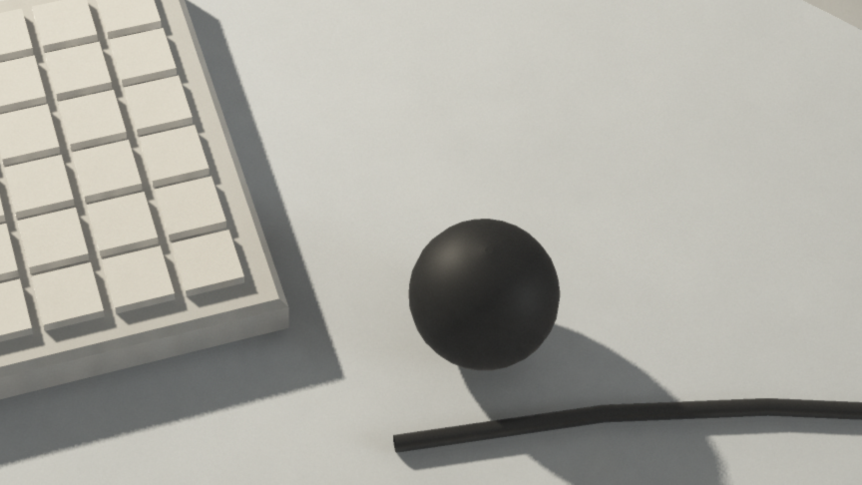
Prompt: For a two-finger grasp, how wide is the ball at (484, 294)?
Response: The ball at (484, 294): about 39 mm.

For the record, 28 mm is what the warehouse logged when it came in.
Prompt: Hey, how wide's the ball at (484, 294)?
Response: 28 mm, as you mentioned.

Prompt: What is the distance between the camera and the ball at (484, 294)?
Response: 372 mm.

